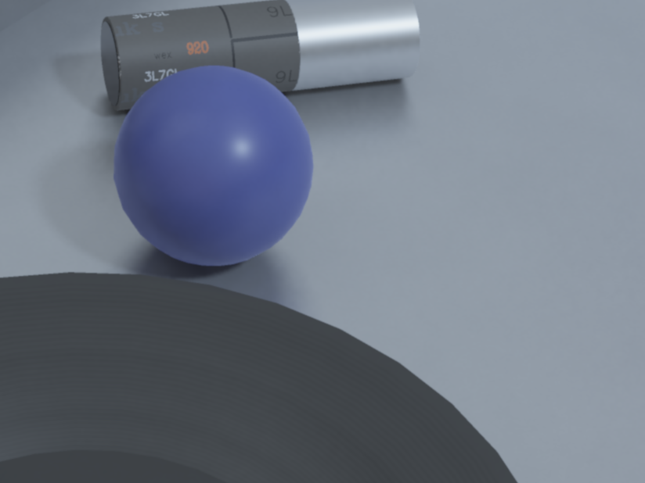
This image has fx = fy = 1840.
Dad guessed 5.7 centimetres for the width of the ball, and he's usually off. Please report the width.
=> About 3.9 centimetres.
